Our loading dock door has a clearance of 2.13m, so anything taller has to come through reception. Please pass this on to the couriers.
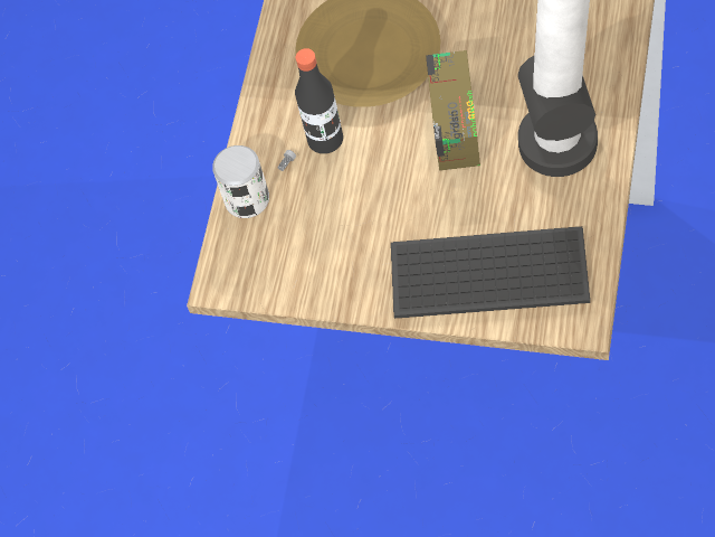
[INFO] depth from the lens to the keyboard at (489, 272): 2.73m
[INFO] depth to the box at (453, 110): 2.8m
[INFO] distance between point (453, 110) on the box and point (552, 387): 1.04m
